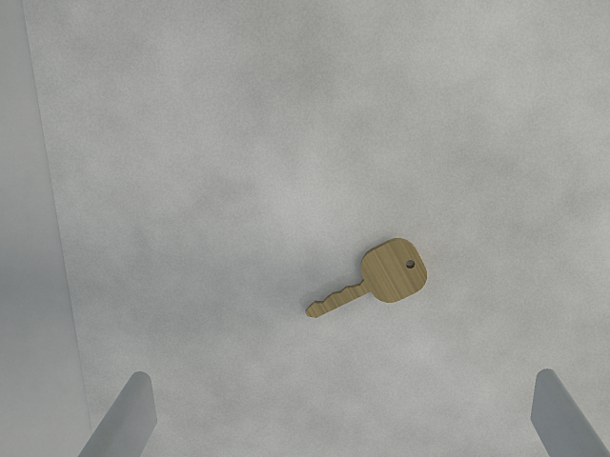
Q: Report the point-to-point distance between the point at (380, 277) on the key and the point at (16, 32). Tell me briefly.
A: Estimated: 17.8 centimeters.
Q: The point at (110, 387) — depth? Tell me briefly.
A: 25 centimeters, roughly.
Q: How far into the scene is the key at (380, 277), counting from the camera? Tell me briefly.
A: About 21.6 centimeters.
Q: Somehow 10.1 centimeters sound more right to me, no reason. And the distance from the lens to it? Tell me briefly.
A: Roughly 21.6 centimeters.
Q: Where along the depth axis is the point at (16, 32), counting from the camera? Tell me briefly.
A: Looks like 20.8 centimeters.
